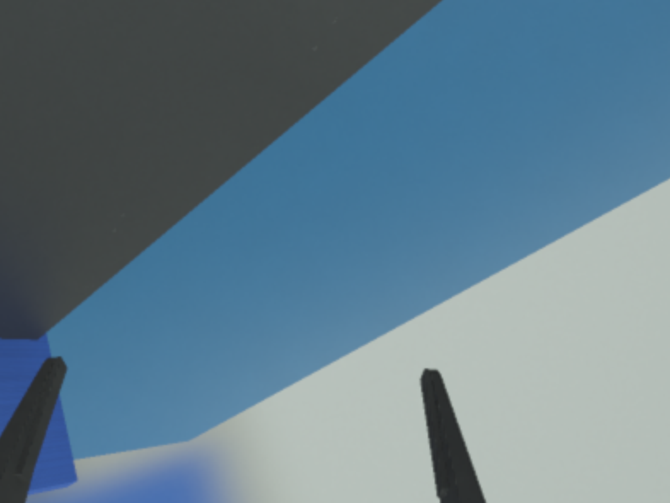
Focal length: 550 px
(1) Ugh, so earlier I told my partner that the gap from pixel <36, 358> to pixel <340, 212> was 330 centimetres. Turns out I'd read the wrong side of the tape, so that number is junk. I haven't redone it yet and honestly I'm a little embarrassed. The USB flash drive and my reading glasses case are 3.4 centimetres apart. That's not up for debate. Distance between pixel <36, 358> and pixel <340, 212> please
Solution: They're about 191.6 centimetres apart.
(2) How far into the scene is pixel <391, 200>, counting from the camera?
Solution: Around 252.1 centimetres.
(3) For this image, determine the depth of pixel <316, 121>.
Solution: Roughly 180.3 centimetres from the viewpoint.
